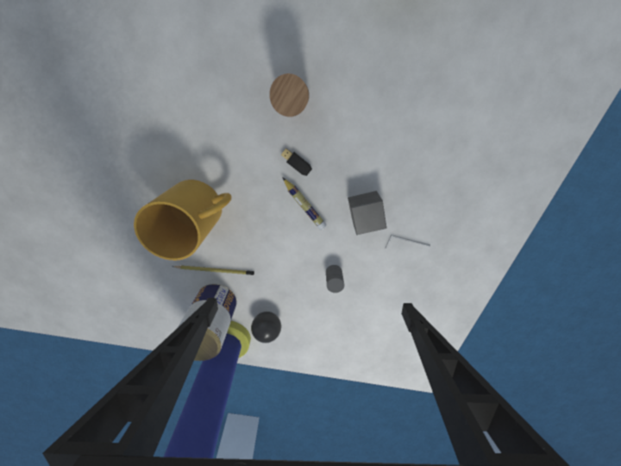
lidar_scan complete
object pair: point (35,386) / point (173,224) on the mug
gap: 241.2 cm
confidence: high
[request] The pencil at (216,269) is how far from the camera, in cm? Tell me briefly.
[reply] Depth: 61.4 cm.
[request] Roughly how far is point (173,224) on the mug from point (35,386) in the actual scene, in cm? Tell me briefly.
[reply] 241.2 cm
